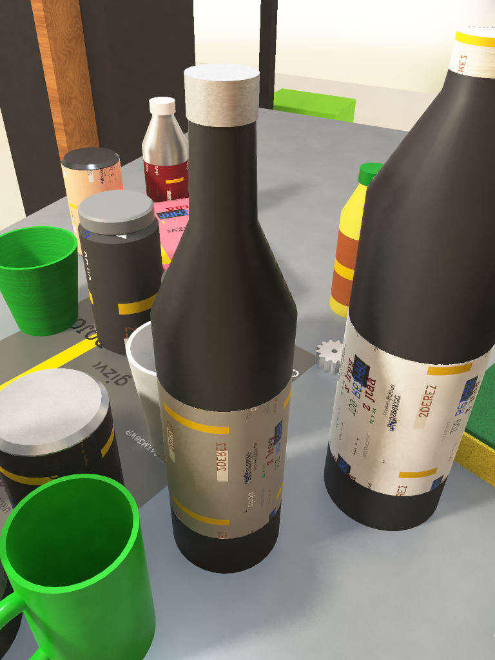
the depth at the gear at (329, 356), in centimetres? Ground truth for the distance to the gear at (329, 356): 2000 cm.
I think there's been a mix-up: it looks like 53.3 cm, not 2000 cm.
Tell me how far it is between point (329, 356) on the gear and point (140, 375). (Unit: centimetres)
21.1 cm
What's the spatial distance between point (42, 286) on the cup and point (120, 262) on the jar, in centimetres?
9.7 cm
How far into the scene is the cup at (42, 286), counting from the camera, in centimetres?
53.2 cm
